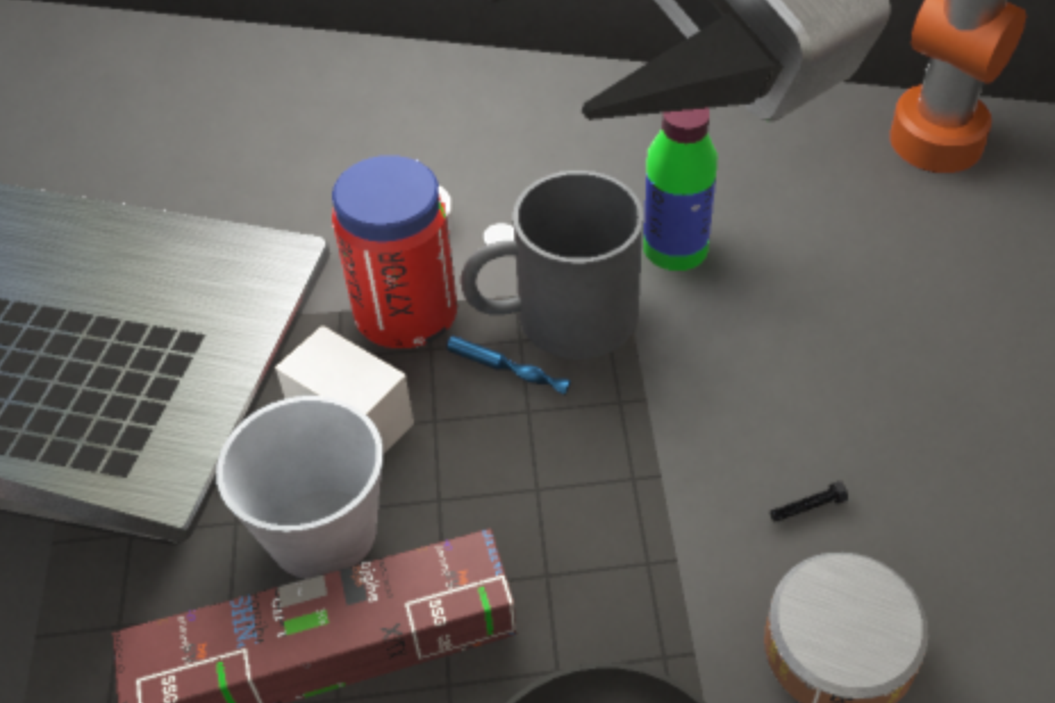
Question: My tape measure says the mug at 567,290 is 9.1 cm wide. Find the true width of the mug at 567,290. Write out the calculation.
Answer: Actual span = 9.1 cm (given)
No estimate is needed, so the answer is 9.1 cm.
